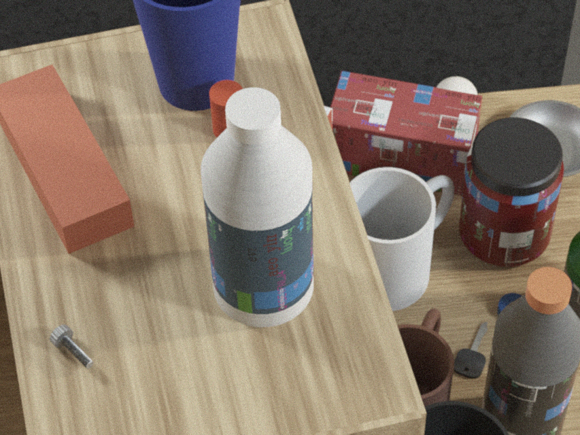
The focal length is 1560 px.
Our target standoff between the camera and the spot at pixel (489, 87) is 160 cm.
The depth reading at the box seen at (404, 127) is 132 cm.
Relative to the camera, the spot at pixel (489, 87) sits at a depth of 192 cm.
